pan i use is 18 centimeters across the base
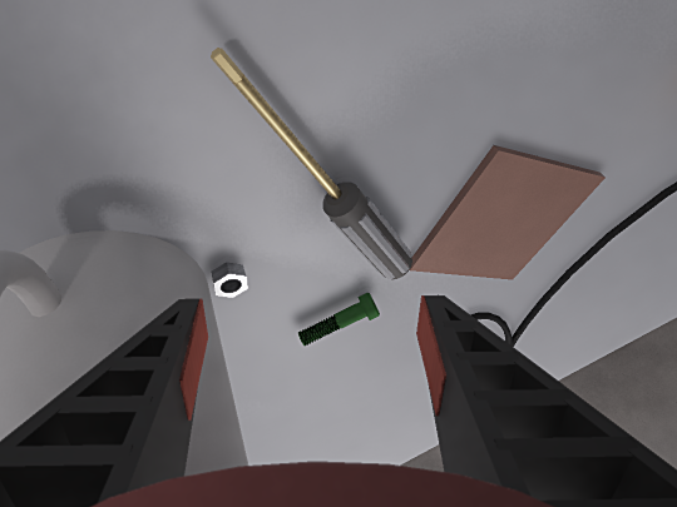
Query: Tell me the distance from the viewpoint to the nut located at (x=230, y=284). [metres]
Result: It's roughly 0.223 m from the lens.
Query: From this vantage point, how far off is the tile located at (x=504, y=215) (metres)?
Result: Its depth is about 0.247 m.
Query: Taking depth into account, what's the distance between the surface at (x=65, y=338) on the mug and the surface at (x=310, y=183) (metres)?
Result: 0.096 m or so.
